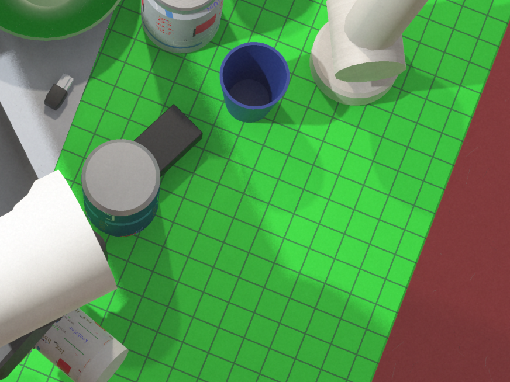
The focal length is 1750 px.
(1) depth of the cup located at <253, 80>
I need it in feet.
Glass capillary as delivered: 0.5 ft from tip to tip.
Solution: 5.8 ft.
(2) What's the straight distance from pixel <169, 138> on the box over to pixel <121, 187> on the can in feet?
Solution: 0.4 ft.
